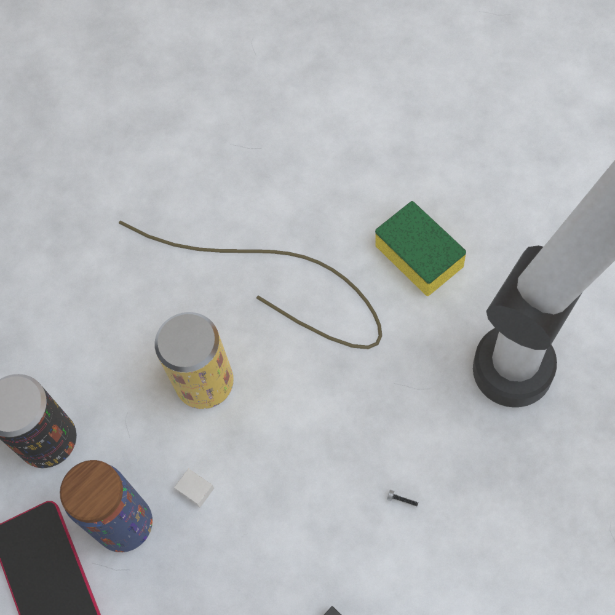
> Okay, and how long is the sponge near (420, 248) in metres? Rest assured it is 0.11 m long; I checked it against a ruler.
0.11 m
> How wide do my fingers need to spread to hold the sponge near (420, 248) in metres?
0.076 m
